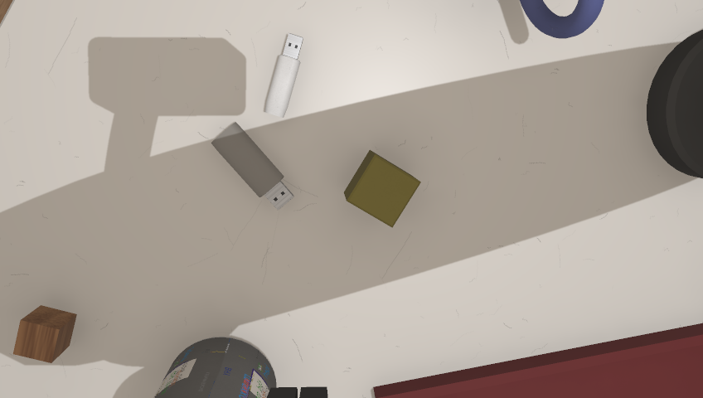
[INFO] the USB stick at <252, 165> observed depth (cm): 27.6
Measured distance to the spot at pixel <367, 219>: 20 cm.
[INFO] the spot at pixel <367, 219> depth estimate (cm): 20
